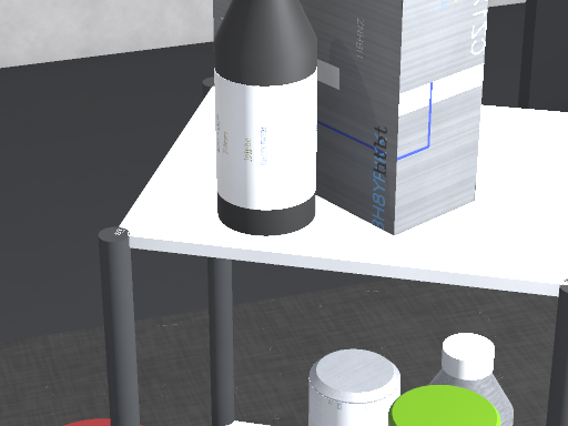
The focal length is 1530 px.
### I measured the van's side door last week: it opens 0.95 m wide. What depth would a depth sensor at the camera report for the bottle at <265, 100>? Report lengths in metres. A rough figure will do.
About 0.74 m

